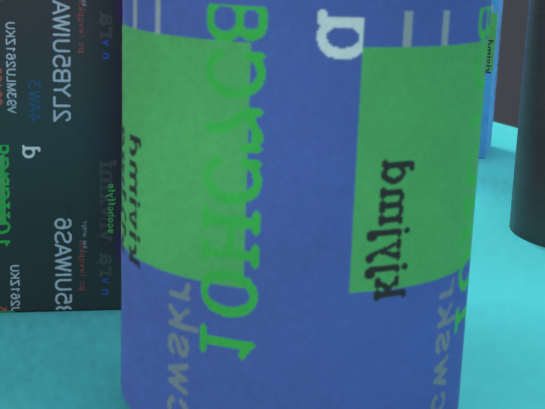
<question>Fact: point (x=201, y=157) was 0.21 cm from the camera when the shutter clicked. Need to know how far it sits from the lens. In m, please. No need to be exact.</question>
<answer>I think there's been a mix-up: it looks like 0.21 m, not 0.21 cm.</answer>
